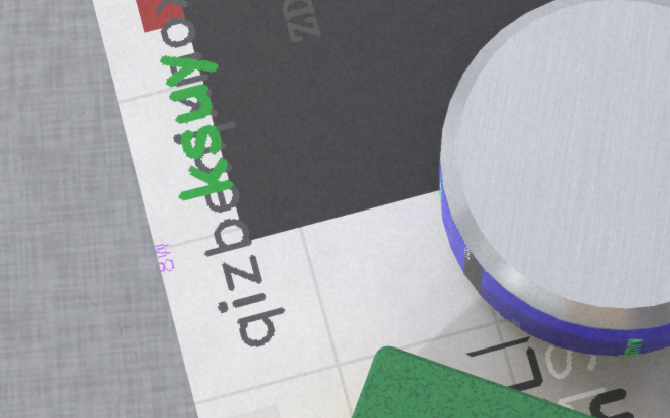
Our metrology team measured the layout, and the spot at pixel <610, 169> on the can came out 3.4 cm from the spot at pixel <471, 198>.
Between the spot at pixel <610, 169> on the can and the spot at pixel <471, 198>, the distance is 3.4 cm.
